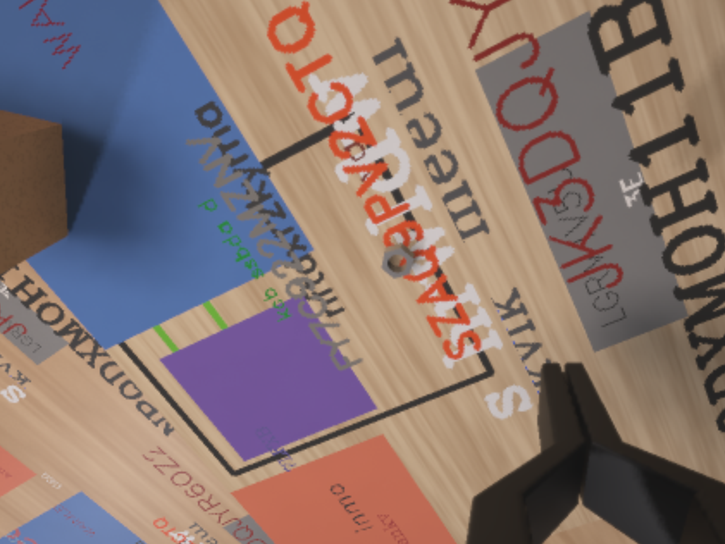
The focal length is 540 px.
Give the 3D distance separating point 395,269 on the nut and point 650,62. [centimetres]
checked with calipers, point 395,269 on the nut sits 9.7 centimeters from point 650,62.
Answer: 9.7 centimeters
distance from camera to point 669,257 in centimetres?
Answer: 16.8 centimeters
